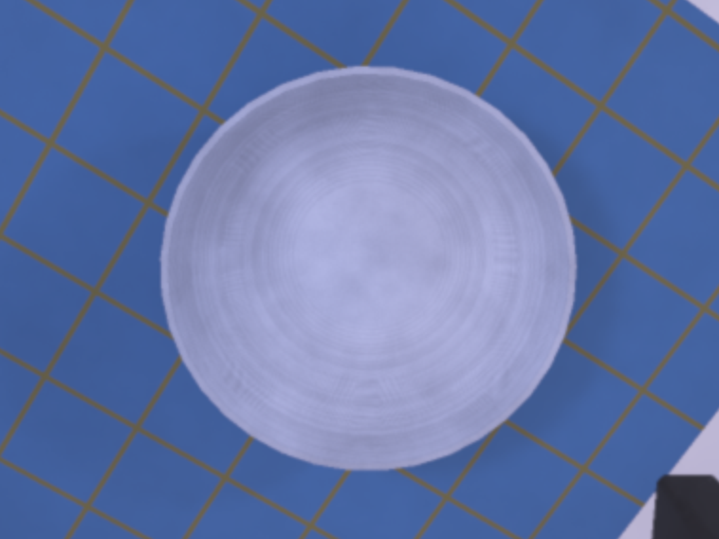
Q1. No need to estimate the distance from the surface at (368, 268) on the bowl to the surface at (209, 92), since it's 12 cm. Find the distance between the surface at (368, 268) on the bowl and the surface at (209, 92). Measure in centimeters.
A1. 12 cm.

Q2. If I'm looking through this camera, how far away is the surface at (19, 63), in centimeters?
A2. ~36 cm.

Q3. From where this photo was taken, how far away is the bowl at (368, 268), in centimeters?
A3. ~38 cm.

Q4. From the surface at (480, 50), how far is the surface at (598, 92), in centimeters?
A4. ~6 cm.

